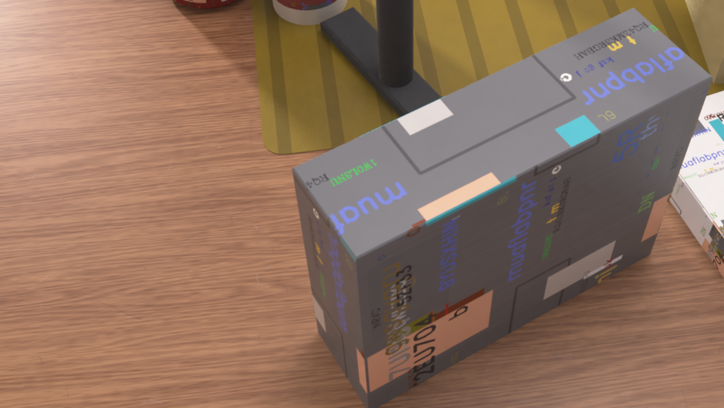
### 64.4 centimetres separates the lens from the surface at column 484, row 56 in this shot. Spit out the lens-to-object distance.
64.4 centimetres

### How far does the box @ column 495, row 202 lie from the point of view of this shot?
about 40.8 centimetres

